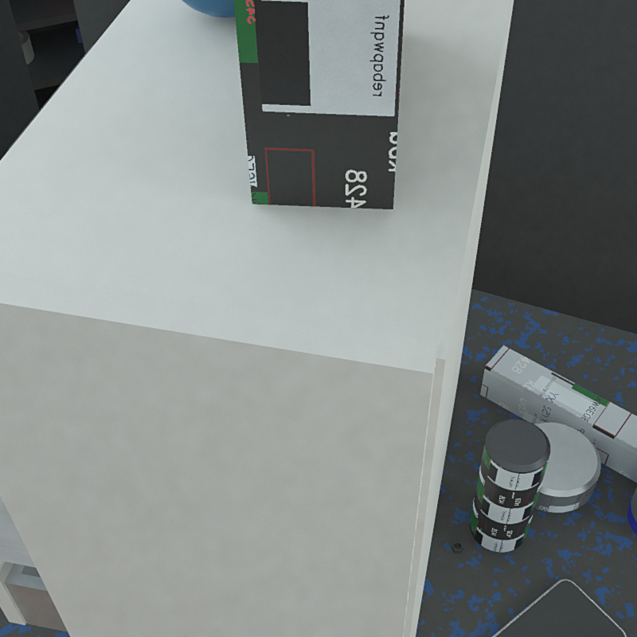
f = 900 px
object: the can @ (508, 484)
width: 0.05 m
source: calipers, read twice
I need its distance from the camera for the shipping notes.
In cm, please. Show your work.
Physical span = 5.0 cm (from the question)
Edge pixels: (478, 478), (538, 493)
Span in pixels = √((538 - 478)² + (493 - 478)²) = 62 px
Distance from the camera = focal length · physical span / span in pixels = 900 · 5.0 / 62 = 72.6 cm
